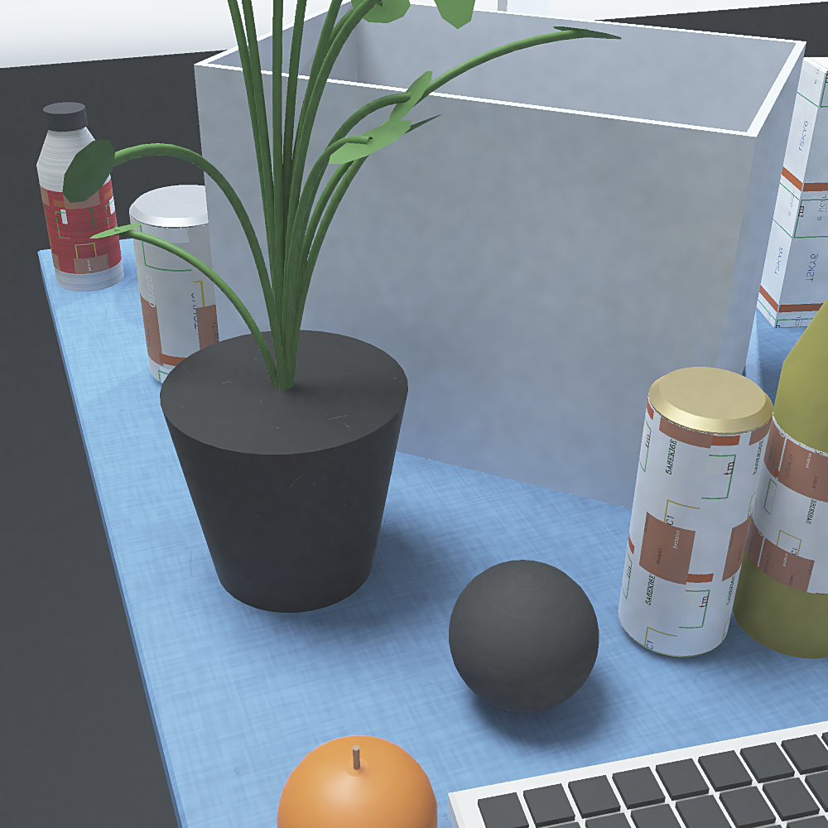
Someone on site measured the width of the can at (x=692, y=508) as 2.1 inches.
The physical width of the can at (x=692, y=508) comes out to 2.1 inches.
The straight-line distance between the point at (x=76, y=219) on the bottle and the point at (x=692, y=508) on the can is 22.4 inches.
